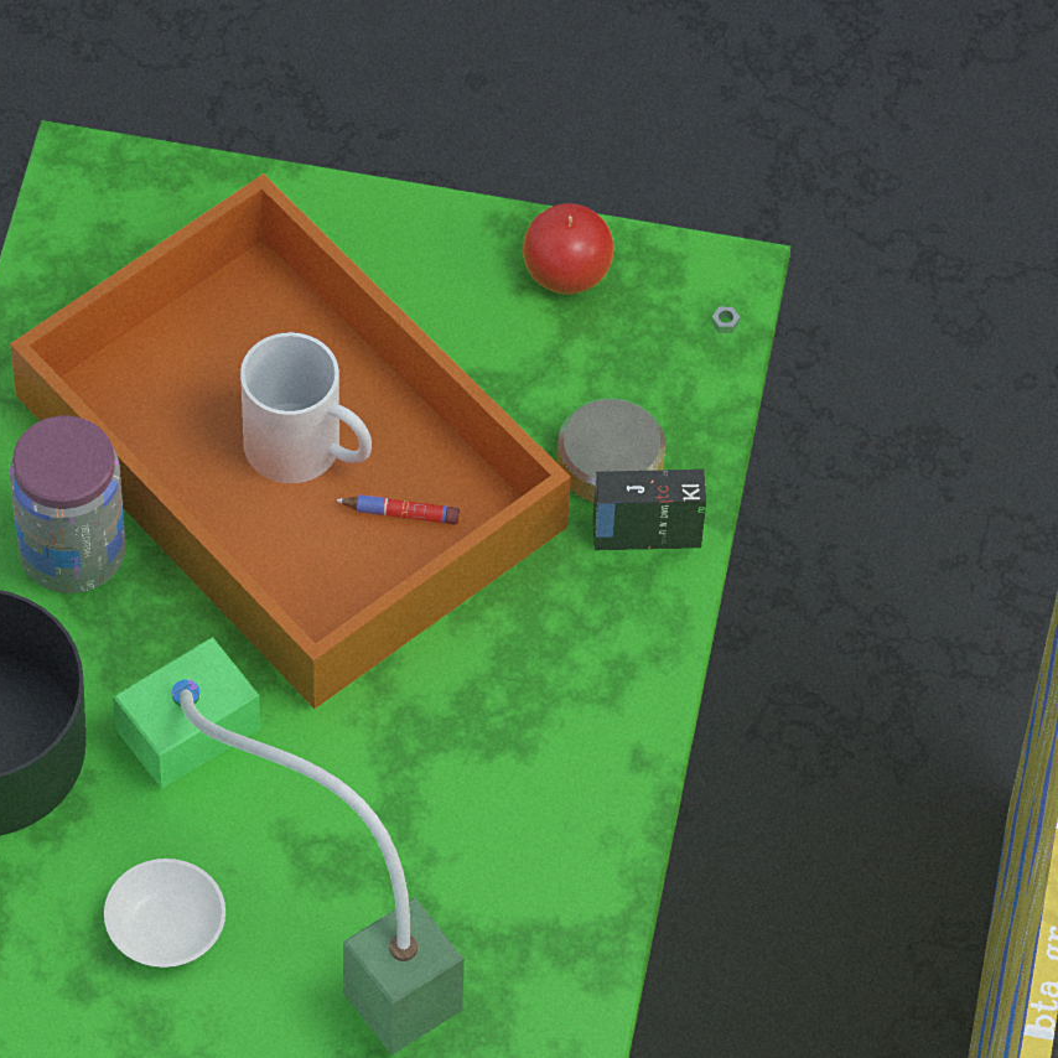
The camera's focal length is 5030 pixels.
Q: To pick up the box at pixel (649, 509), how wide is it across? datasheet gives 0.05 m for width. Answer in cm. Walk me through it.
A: Physical size ≈ 5.0 cm (your figure)
So the width is 5.0 cm.
